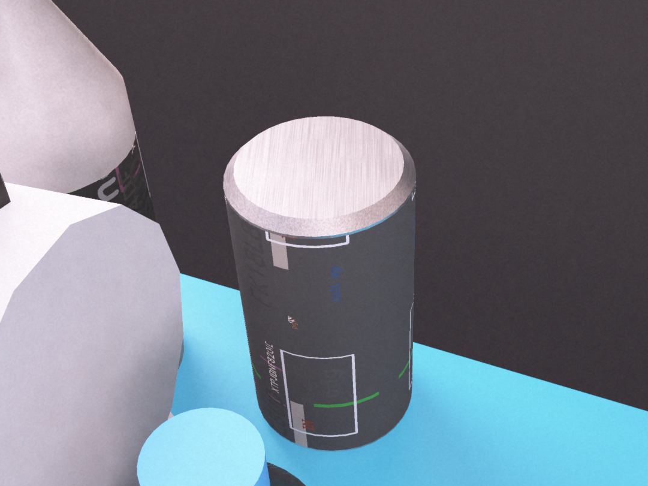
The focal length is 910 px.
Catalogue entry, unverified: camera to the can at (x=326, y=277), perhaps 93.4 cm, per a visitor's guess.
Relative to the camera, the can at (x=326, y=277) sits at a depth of 29.8 cm.
